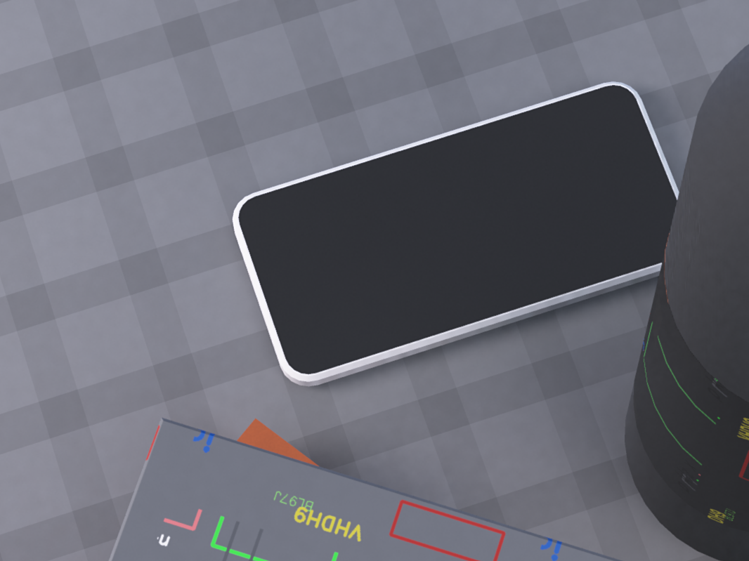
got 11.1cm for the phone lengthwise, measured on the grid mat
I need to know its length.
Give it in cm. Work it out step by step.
Physical span ~ 11.1 cm, as given
No estimate is needed, so the answer is 11.1 cm.
